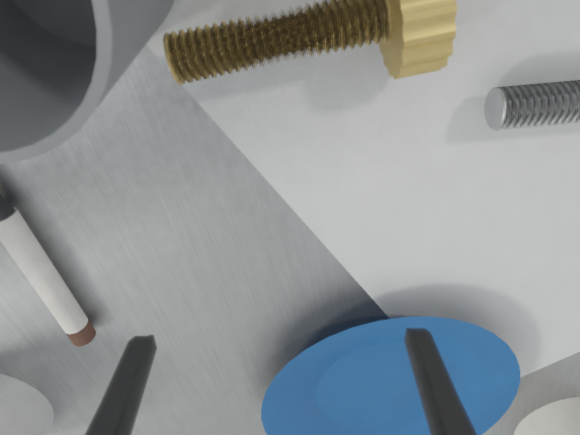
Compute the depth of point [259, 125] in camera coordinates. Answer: 0.22 metres
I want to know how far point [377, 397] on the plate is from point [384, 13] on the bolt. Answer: 0.28 metres
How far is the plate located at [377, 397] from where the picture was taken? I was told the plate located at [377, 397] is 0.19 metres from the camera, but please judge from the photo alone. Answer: 0.34 metres
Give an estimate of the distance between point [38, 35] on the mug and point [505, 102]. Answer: 0.19 metres
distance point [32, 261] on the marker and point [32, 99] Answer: 0.13 metres
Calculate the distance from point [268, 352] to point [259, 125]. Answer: 0.17 metres
